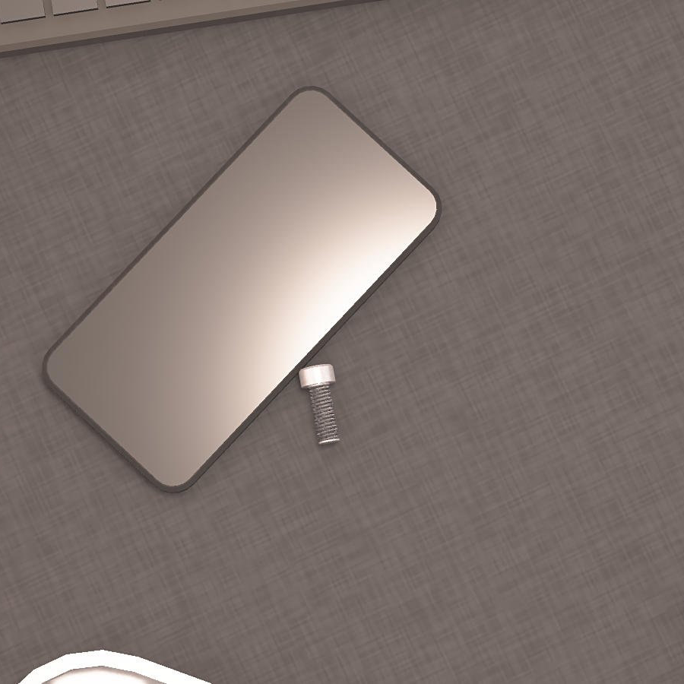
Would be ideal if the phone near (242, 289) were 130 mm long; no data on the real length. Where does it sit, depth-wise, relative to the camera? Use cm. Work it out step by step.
Physical size ≈ 14.5 cm
Edges: (102, 436), (381, 140)
Size in the image = √((381 - 102)² + (436 - 140)²) = 407 px
Focal length ≈ 3360 px
Depth = focal length · physical size / size in the image = 3360 · 14.5 / 407 = 119.7 cm
